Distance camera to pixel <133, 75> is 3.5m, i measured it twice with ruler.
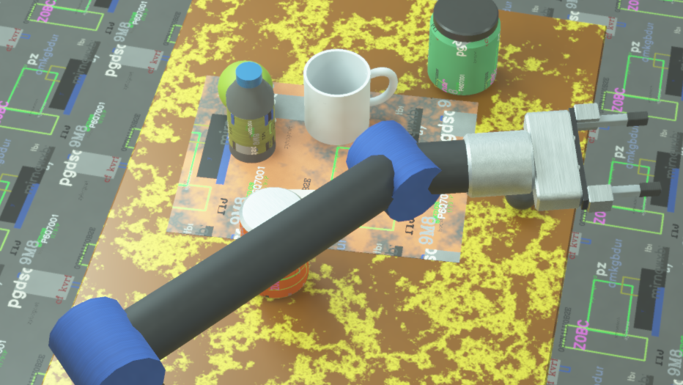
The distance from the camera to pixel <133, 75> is 3.5m.
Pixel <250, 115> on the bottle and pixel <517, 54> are 0.4m apart.
